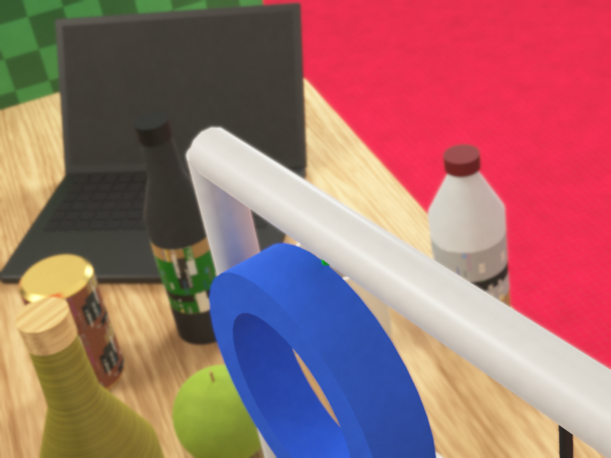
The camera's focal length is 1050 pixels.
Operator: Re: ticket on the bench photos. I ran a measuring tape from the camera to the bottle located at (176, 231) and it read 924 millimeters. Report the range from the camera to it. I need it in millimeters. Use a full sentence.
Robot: The bottle located at (176, 231) sits 924 millimeters from the camera.
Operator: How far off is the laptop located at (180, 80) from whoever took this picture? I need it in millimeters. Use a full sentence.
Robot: The camera is separated from the laptop located at (180, 80) by 1238 millimeters.
